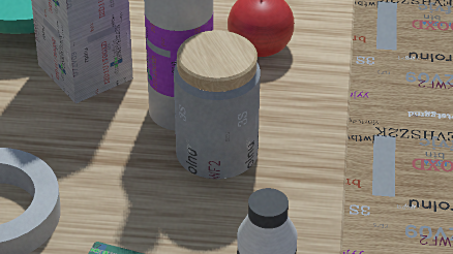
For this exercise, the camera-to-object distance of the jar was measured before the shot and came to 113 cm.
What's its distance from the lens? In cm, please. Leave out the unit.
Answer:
113
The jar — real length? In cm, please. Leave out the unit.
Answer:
12.8
